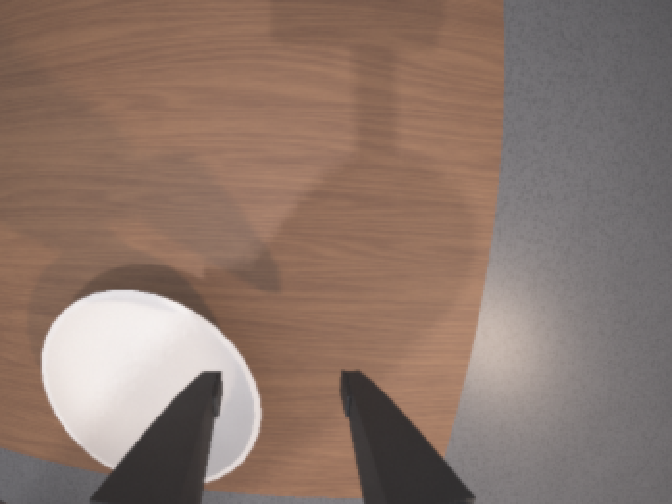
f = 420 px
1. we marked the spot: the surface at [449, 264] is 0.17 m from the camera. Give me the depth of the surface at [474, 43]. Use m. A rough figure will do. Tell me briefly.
0.15 m.
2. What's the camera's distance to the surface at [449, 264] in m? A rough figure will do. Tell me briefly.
Using the given value, 0.17 m.
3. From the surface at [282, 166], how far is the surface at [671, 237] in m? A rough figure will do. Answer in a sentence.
I get 0.2 m.
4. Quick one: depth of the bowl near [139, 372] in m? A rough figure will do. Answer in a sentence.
The depth is 0.17 m.
